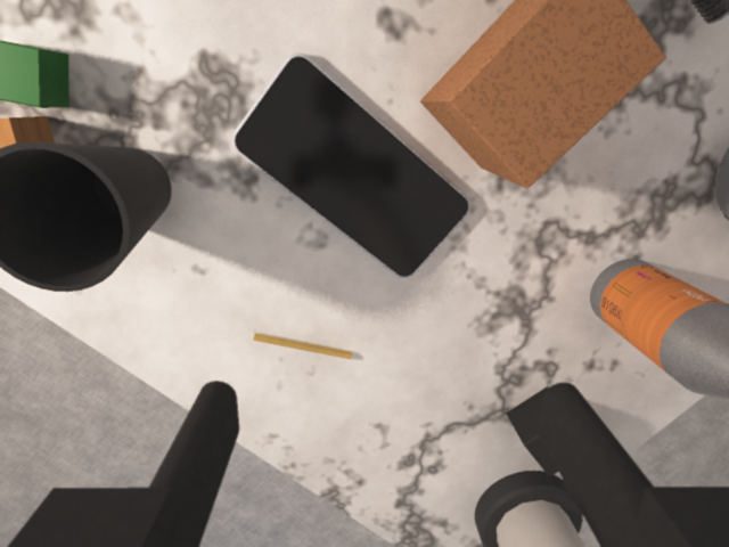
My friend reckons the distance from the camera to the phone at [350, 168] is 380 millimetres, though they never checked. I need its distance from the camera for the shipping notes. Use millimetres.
About 304 millimetres from the camera.
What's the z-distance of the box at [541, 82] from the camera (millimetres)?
223 millimetres, roughly.
